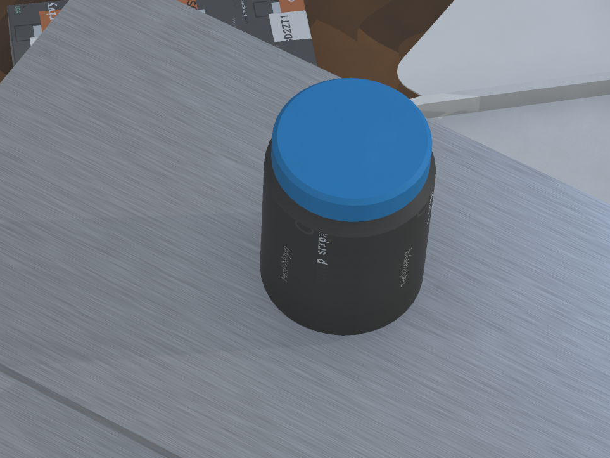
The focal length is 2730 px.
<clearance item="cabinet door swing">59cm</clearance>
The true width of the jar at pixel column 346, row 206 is 7cm.
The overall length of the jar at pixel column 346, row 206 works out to 11cm.
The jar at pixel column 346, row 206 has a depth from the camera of 109cm.
